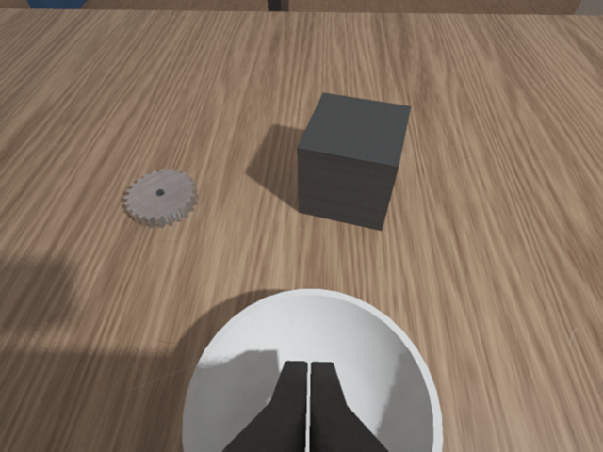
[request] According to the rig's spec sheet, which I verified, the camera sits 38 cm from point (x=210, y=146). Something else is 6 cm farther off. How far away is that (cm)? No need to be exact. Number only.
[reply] 44
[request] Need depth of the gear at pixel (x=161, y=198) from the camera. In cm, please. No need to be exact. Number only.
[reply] 32
